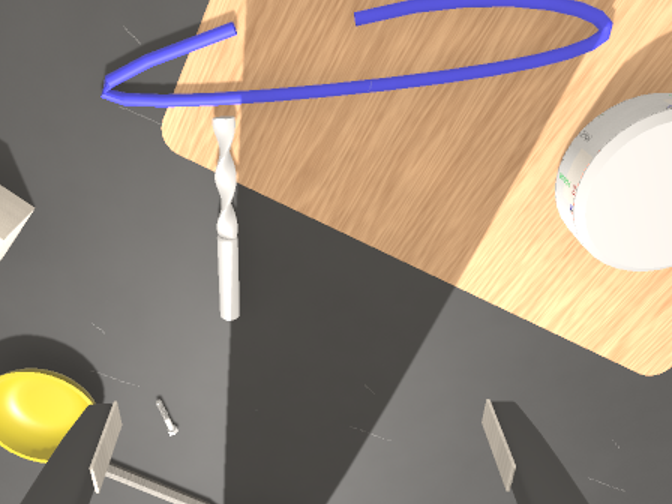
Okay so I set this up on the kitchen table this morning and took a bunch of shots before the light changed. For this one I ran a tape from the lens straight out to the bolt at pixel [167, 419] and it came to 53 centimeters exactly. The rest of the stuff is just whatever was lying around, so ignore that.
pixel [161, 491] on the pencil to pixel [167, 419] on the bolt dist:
9 centimeters
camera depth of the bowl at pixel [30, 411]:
52 centimeters
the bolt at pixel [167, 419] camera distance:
53 centimeters
